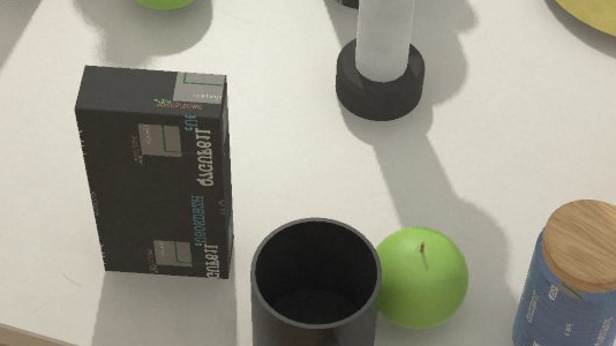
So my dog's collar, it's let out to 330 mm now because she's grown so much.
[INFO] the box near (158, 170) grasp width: 95 mm
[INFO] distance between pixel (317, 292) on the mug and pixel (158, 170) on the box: 166 mm
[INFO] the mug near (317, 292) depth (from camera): 945 mm
